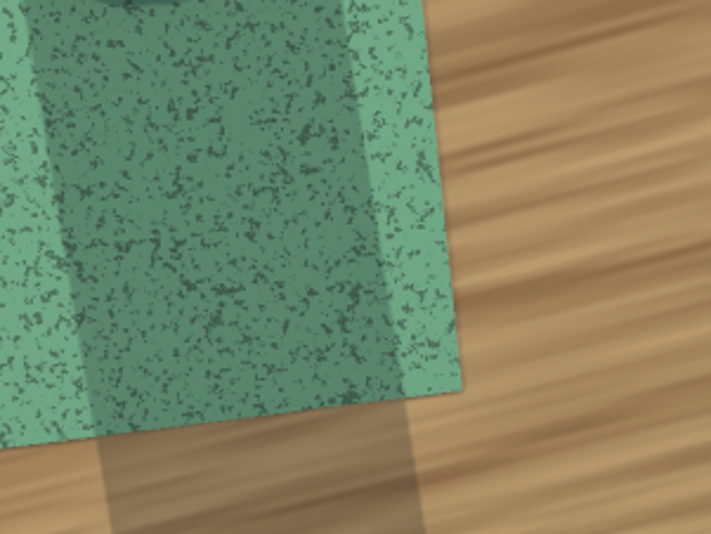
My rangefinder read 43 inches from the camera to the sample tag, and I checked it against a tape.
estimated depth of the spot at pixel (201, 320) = 6 inches
